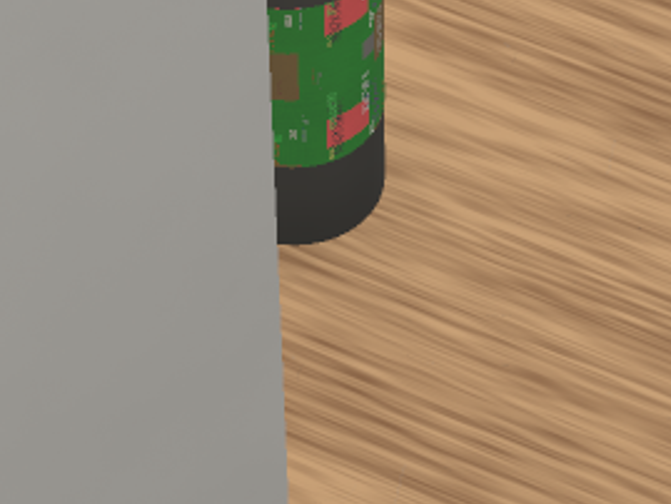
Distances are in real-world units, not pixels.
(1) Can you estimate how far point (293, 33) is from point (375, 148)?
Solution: I get 8 cm.
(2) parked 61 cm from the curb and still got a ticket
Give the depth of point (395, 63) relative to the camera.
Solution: Point (395, 63) sits about 119.4 cm away.
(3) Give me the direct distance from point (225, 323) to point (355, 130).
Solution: That's roughly 36 cm.
